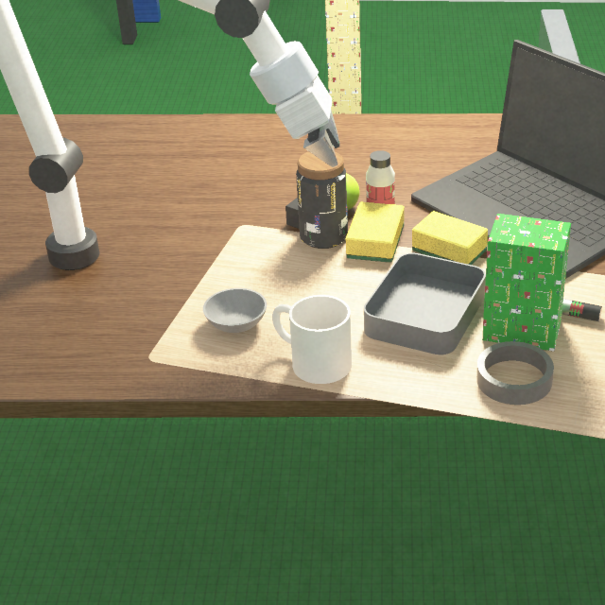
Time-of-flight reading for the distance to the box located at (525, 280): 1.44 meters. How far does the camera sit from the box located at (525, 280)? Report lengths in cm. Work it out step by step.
Depth ~ 144.0 cm (as stated)
So the depth is 144.0 cm.
